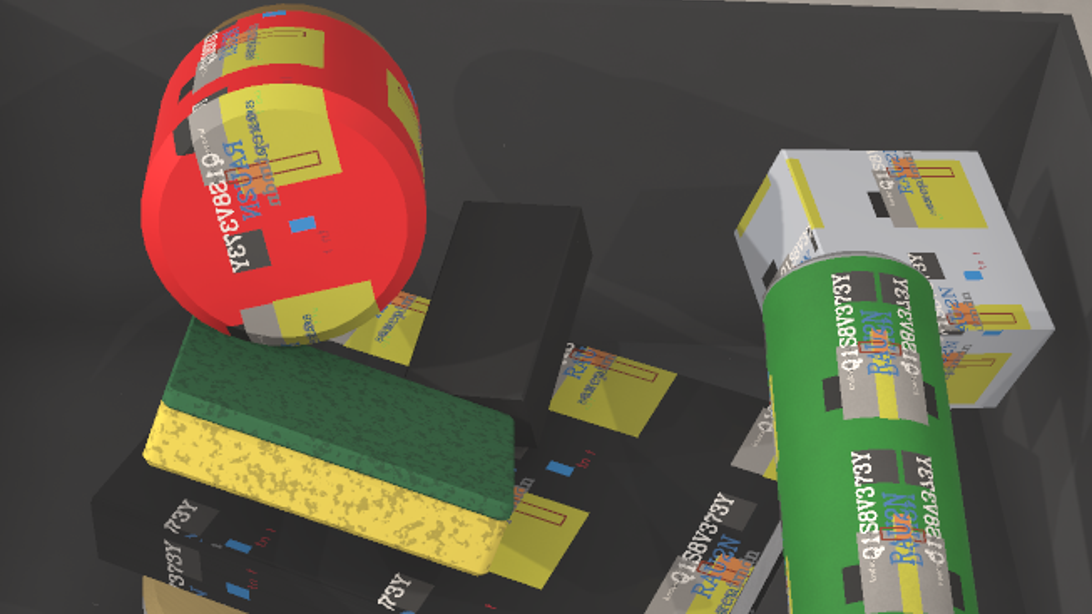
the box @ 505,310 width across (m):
0.047
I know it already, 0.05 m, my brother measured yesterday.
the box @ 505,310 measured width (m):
0.05
